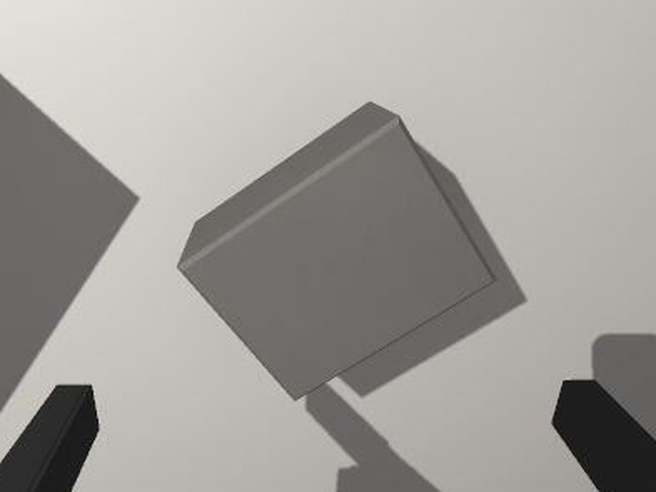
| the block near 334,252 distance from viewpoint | 11.6 cm. |
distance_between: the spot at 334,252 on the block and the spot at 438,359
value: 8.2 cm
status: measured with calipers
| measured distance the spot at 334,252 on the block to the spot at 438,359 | 8.2 cm. |
